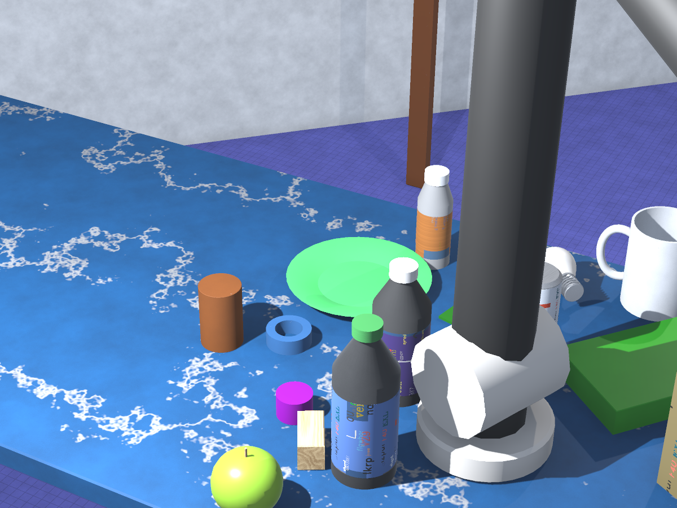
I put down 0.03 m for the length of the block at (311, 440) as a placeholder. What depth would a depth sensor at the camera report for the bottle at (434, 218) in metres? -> 1.65 m
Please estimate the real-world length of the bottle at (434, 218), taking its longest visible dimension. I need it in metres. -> 0.13 m
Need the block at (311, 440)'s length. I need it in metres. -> 0.06 m
